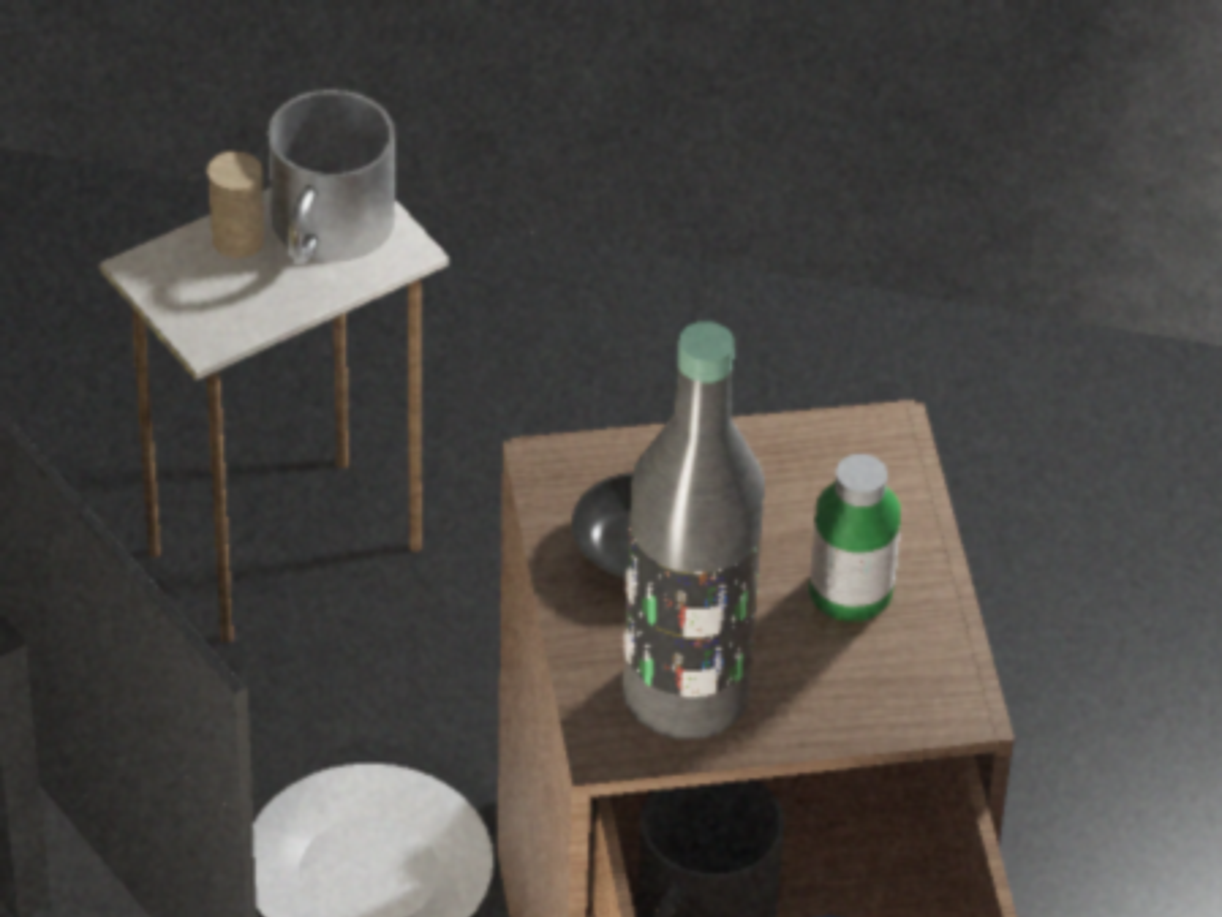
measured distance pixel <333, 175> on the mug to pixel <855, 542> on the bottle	0.54 m.
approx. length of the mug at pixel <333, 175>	0.11 m.
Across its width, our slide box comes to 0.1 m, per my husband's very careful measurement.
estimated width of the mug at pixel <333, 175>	0.08 m.
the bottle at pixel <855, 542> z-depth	3.01 m.
